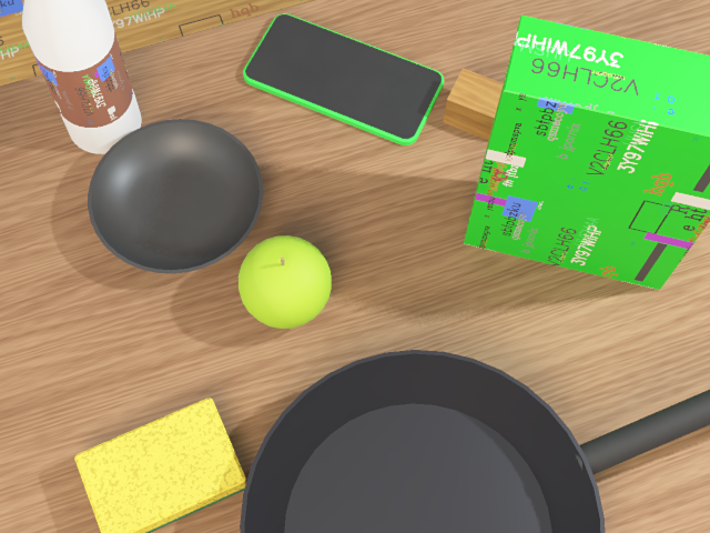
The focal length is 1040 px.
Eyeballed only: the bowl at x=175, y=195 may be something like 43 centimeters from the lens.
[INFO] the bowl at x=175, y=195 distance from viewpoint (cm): 83
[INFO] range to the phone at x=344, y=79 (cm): 87
